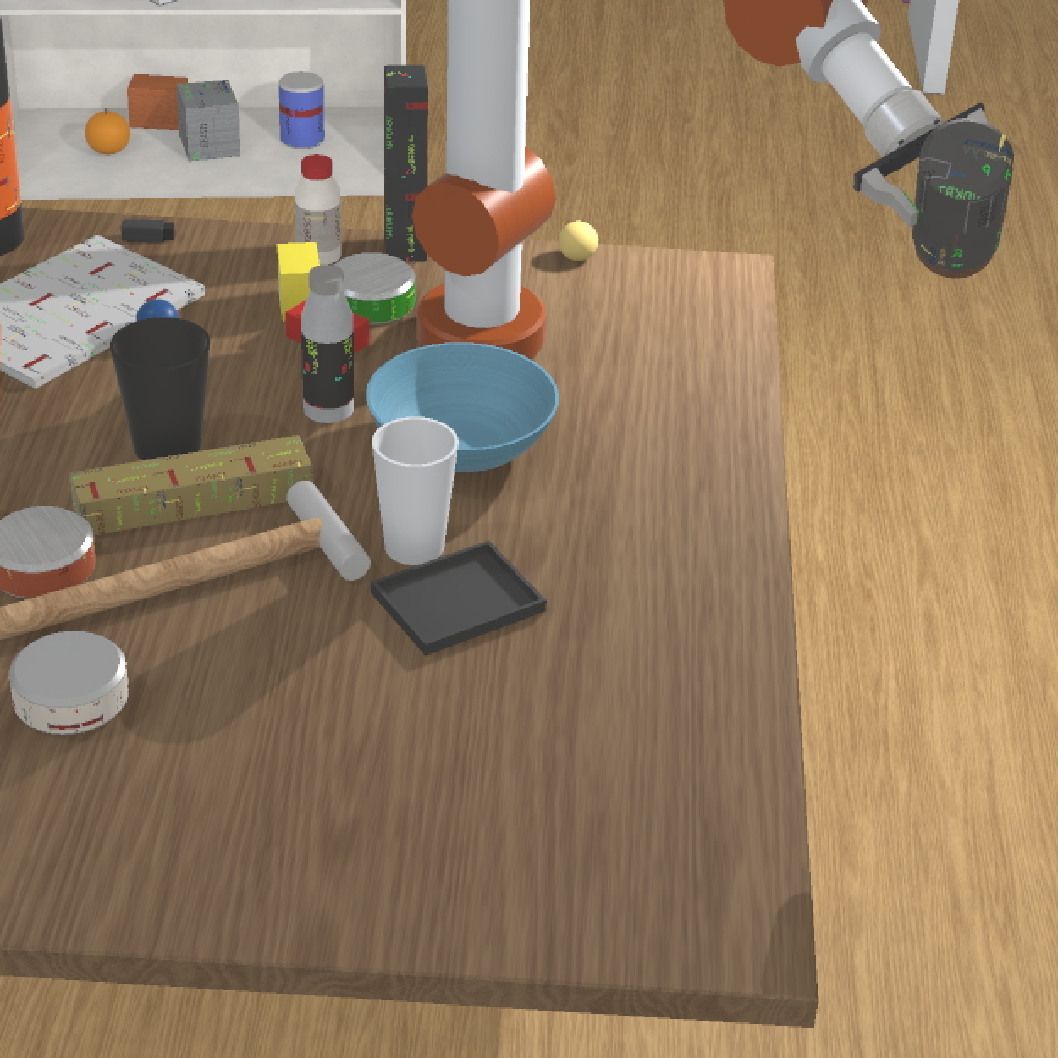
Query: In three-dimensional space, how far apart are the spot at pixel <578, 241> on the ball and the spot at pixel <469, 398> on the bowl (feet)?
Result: 0.9 ft
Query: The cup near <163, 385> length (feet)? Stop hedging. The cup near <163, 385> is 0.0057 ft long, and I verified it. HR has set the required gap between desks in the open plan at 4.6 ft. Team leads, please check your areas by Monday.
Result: About 0.4 ft, going by the photo. Is 0.0057 ft a typo?
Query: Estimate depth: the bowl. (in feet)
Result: 6.6 ft
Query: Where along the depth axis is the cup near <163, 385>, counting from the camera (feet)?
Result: 6.1 ft
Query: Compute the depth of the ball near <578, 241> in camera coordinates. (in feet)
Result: 7.3 ft
